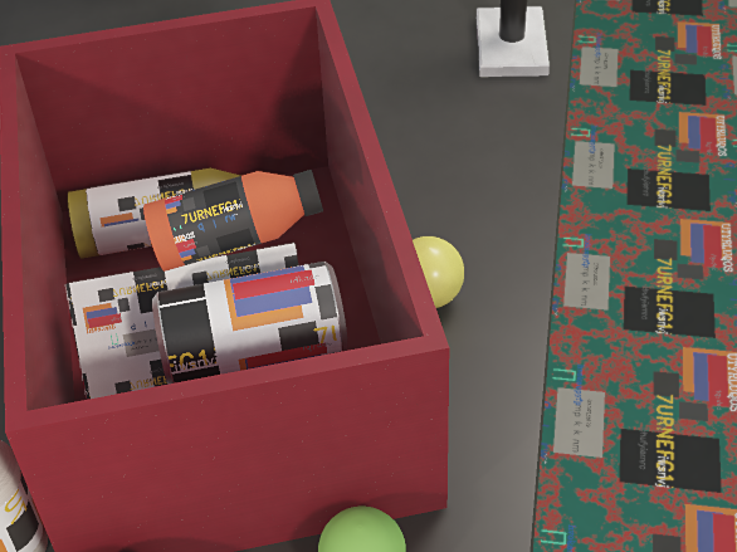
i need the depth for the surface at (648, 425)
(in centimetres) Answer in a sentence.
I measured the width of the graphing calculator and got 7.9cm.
I'd estimate 192.4cm.

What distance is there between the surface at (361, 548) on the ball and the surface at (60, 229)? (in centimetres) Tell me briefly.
~42.5cm

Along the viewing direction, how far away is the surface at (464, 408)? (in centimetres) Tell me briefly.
Close to 92.2cm.

